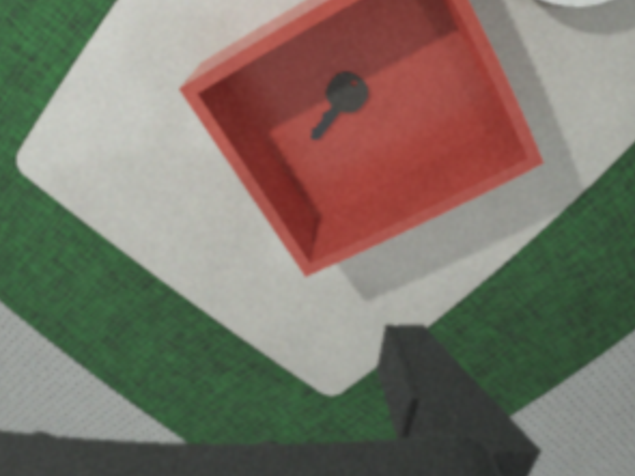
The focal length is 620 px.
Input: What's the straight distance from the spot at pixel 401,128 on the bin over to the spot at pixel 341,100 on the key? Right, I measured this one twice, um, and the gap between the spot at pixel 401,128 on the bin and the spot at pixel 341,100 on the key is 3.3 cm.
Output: 3.3 cm
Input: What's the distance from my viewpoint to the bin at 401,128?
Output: roughly 29.5 cm
